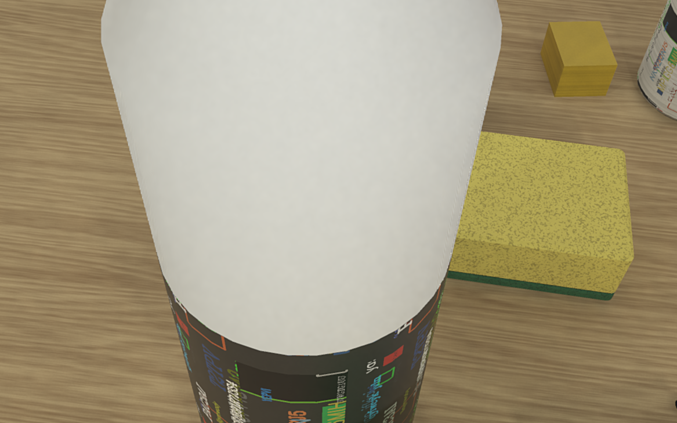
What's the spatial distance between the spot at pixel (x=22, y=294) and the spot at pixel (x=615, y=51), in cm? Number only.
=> 38.9
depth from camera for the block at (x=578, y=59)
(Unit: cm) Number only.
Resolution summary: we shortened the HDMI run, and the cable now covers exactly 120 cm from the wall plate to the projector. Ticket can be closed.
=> 48.3
